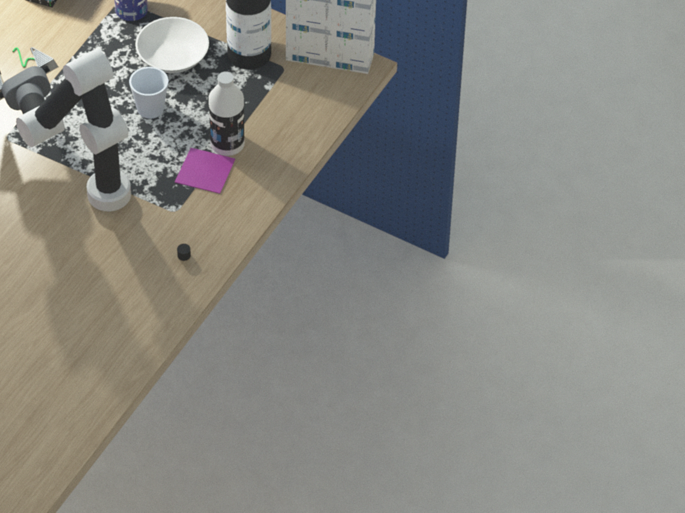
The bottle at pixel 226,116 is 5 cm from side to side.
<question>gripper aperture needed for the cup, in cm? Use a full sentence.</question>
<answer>Edge to edge, the cup spans 5 cm.</answer>
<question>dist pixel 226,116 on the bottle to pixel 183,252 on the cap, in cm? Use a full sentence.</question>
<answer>As the crow flies, pixel 226,116 on the bottle to pixel 183,252 on the cap is 22 cm.</answer>
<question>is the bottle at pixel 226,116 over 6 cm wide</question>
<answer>No.</answer>
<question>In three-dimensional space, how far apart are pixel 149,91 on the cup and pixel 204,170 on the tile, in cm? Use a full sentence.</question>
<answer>Measured in 3D, the distance from pixel 149,91 on the cup to pixel 204,170 on the tile is 17 cm.</answer>
